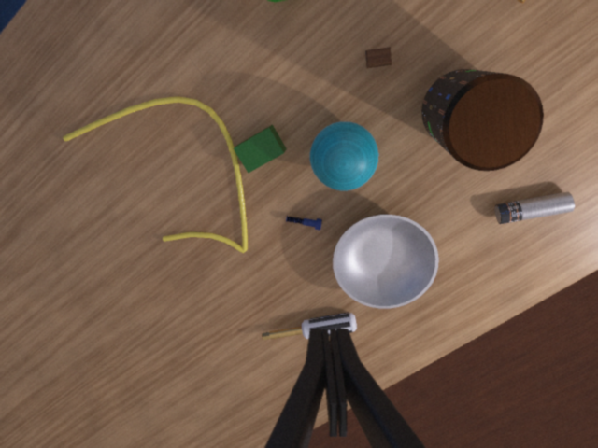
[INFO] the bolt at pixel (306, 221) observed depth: 49 cm
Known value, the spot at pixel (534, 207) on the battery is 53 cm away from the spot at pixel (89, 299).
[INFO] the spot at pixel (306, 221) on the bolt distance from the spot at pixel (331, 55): 17 cm
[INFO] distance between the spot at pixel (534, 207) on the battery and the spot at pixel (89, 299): 53 cm
